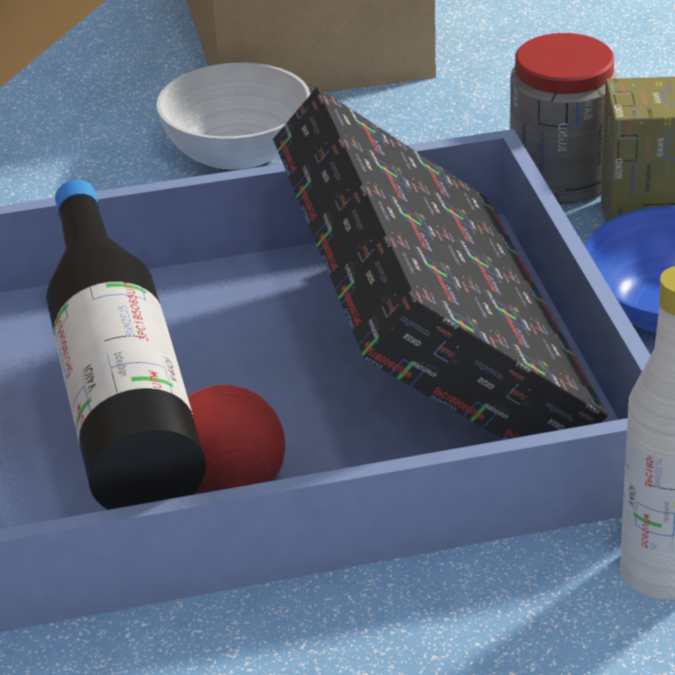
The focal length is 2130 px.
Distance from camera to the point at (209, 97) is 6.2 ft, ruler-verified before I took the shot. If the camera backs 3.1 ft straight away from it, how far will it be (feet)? 9.3 ft
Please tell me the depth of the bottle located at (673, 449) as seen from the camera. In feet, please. about 4.3 ft
